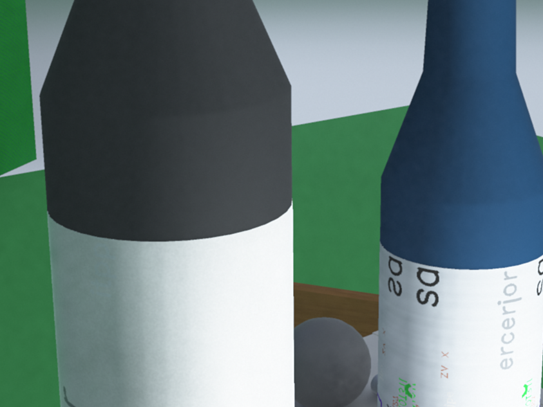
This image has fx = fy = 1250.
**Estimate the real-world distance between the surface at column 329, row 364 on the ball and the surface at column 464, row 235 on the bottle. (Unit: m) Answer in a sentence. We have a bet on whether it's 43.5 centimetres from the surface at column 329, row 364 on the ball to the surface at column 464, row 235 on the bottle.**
My estimate is 0.15 m.

